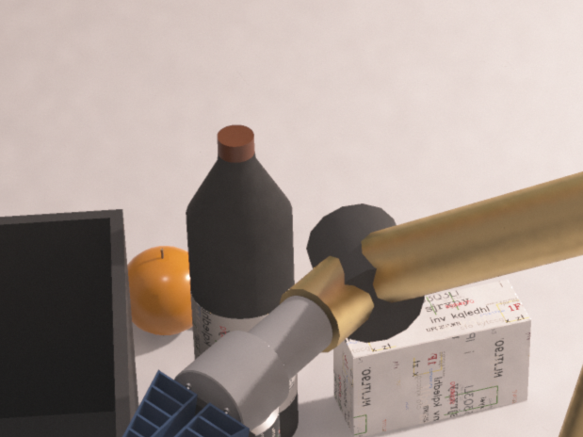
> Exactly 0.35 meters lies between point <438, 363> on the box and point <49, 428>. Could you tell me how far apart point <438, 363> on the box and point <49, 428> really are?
Measured point to point, point <438, 363> on the box and point <49, 428> are 0.35 meters apart.
